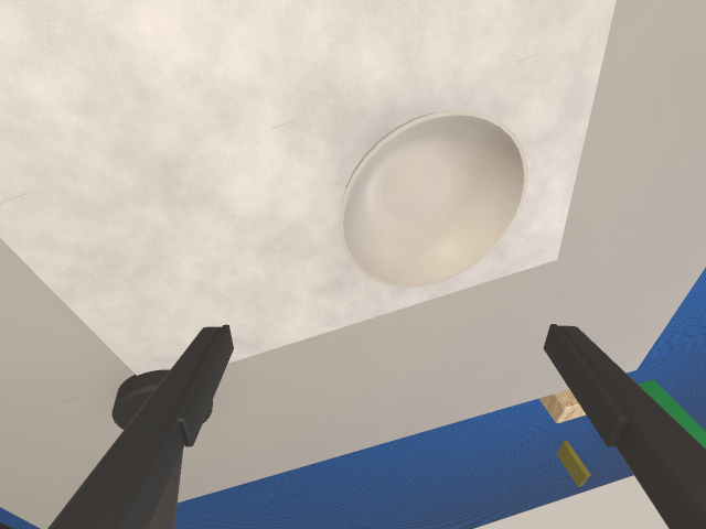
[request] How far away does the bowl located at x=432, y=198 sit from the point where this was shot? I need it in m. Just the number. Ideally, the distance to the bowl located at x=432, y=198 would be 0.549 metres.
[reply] 0.313
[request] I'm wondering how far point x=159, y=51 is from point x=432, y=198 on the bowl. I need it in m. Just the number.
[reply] 0.212
